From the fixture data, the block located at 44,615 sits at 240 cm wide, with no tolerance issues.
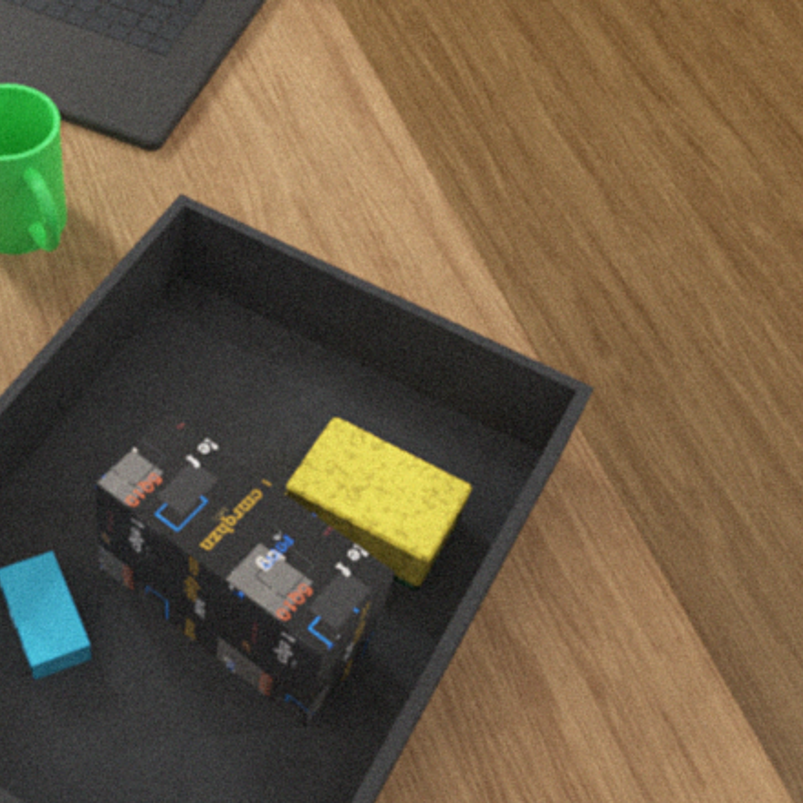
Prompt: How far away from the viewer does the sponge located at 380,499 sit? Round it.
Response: 76 cm

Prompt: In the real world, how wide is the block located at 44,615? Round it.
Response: Roughly 3 cm. The 240 cm figure must have the wrong number or unit.

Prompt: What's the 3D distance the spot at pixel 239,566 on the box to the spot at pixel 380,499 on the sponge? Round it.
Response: 13 cm

